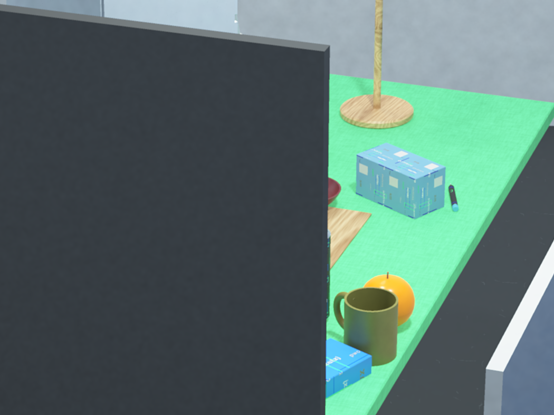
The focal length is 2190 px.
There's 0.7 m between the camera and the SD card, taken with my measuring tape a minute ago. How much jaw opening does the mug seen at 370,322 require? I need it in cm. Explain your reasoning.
Depth: about 293.2 cm
Edge pixels: (340, 326), (397, 326)
Size in pixels = 397 - 340 = 57 px
Real size = depth * size in pixels / focal length = 293.2 * 57 / 2190 = 7.6 cm
